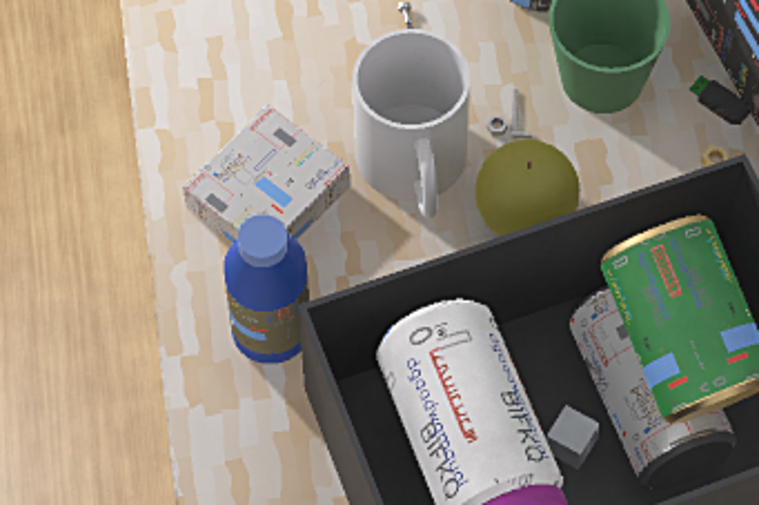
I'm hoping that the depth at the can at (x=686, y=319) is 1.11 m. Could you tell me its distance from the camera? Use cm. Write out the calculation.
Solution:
Physical size: about 7.1 cm
Edge pixels: (633, 340), (742, 296)
Size in the image = sqrt((742 - 633)^2 + (340 - 296)^2) = 118 px
Focal length: about 2530 px
Distance = focal length * physical size / size in the image = 2530 * 7.1 / 118 = 152.2 cm
